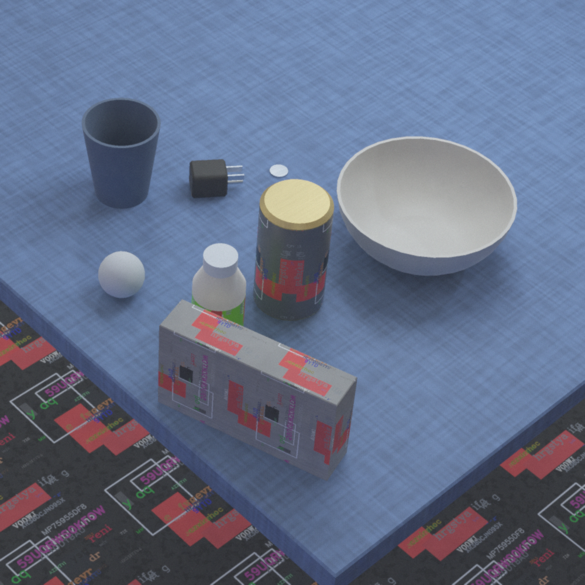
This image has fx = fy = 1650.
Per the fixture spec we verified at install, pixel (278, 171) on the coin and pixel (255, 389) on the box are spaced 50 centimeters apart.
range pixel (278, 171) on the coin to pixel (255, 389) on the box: 50 centimeters
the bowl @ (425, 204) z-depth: 224 centimeters
